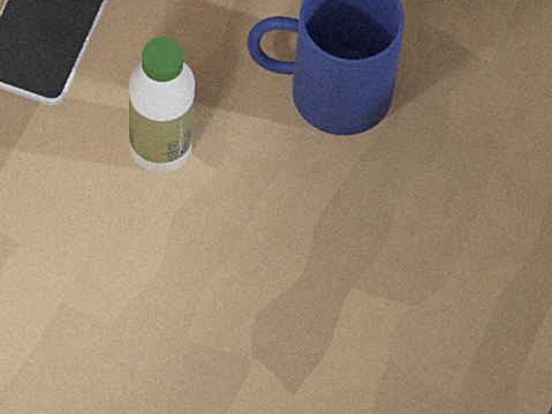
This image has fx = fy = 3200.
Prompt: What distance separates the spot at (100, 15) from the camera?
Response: It's about 244 centimeters away.

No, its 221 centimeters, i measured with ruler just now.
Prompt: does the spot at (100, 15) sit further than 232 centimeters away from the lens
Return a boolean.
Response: False

